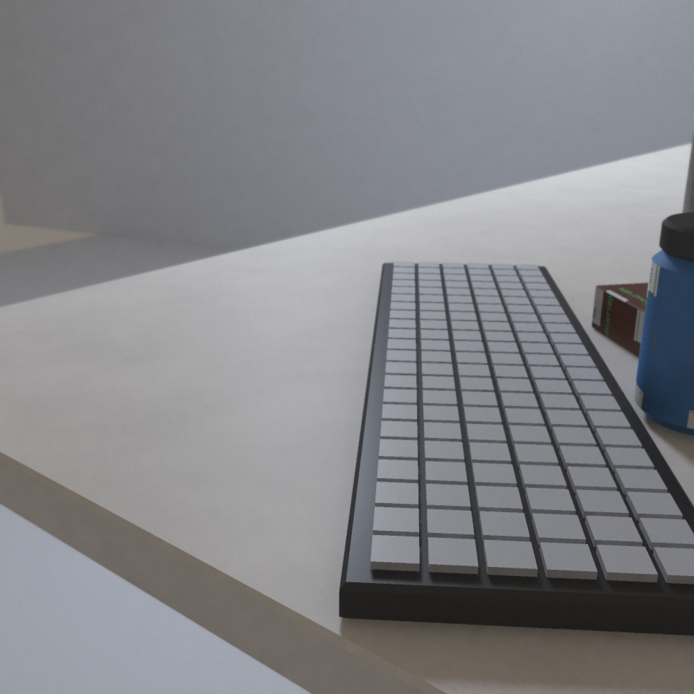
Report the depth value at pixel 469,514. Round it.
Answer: 12 inches
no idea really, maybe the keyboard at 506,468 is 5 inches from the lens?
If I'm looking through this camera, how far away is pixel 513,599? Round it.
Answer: 10 inches
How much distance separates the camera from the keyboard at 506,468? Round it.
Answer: 13 inches
